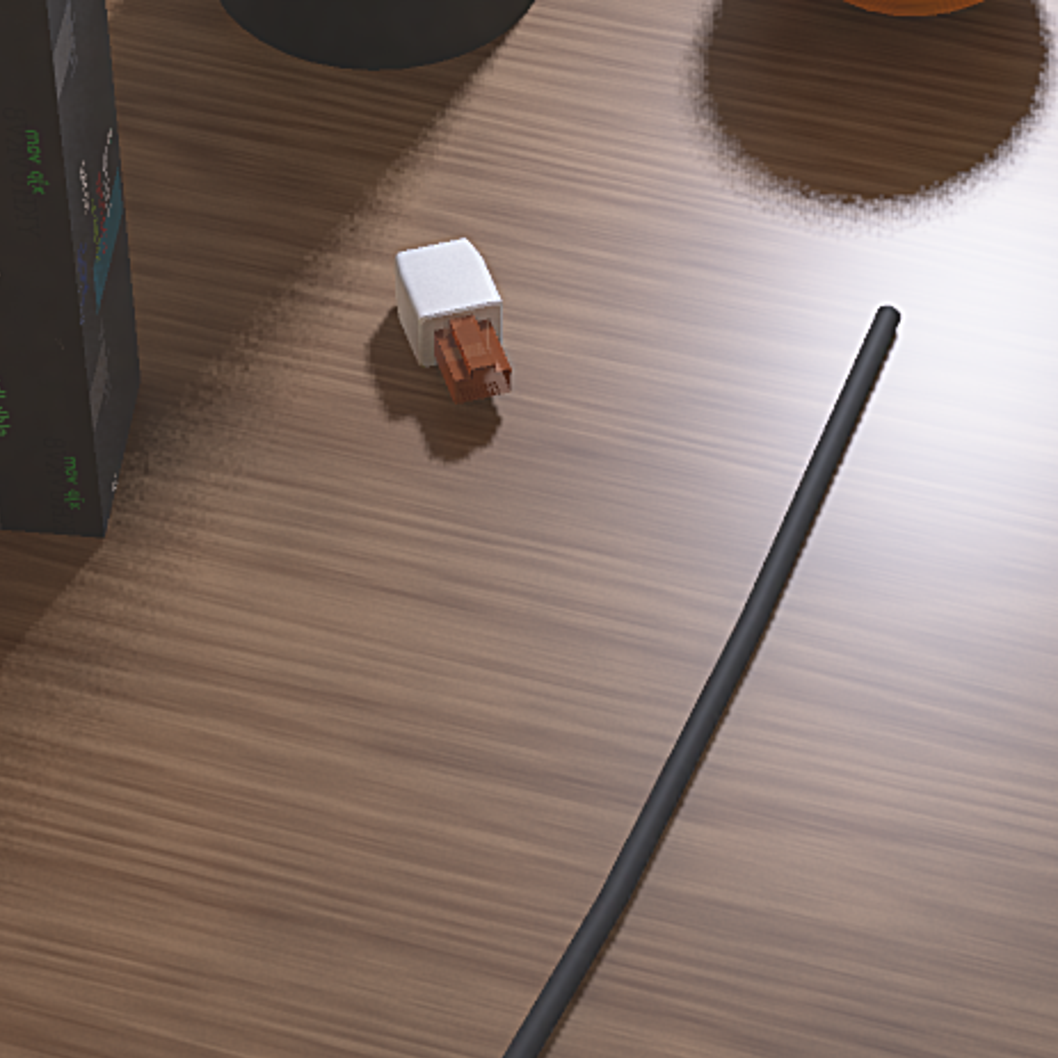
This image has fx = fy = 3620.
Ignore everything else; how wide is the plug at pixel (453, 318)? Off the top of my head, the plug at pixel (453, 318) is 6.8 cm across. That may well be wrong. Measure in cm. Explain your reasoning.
Distance ~ 71.9 cm
Opposite edges: (405, 333), (501, 312)
Size in the image = sqrt((501 - 405)**2 + (333 - 312)**2) = 98 px
Physical size = distance * size in the image / focal length = 71.9 * 98 / 3620 = 1.9 cm
